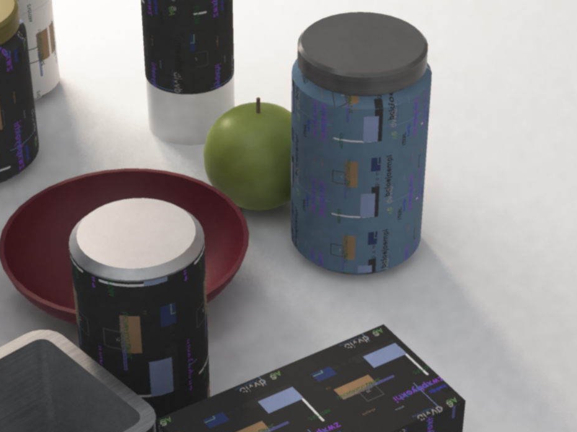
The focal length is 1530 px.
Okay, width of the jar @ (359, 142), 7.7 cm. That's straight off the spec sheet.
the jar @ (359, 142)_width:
7.7 cm
